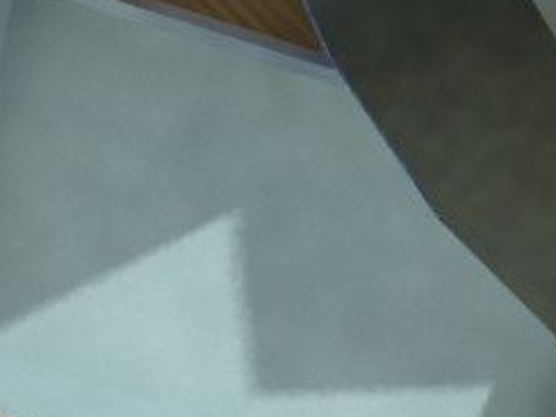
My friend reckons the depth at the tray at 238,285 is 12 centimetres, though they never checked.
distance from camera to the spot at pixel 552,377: 15.2 centimetres
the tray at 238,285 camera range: 14.7 centimetres
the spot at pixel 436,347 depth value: 15.1 centimetres
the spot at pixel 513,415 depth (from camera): 15.5 centimetres
